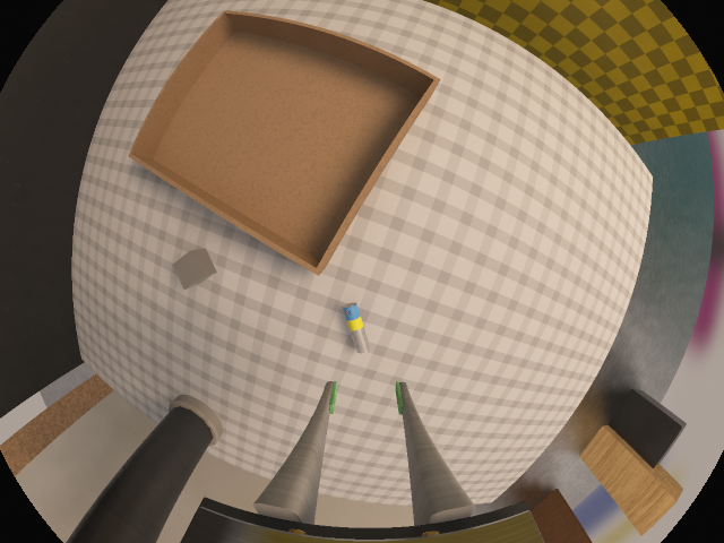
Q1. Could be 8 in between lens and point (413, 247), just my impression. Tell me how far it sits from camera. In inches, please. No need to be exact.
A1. 9 in

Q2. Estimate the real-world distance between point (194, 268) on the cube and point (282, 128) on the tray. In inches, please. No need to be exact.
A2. 6 in

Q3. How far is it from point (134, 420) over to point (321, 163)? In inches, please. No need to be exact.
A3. 29 in

